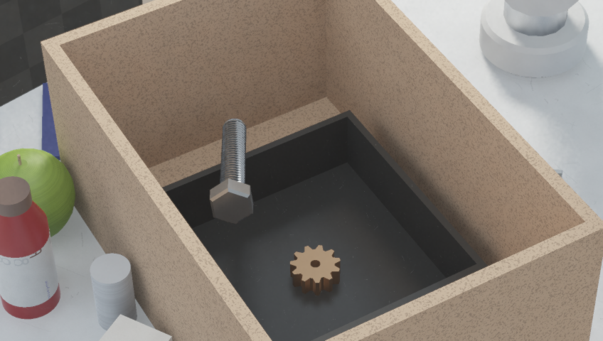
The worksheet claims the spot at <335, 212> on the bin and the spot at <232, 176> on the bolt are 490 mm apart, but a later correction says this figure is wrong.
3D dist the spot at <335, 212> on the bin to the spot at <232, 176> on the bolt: 120 mm
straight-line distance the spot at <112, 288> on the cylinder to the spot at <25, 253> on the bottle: 71 mm
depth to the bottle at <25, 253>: 1291 mm
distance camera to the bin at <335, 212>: 1412 mm
